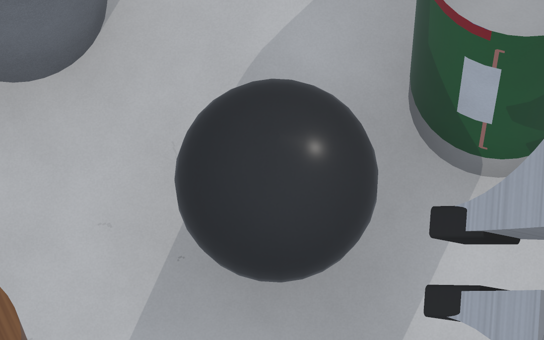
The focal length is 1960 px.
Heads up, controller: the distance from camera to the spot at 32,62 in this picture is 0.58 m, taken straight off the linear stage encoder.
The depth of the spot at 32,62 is 0.58 m.
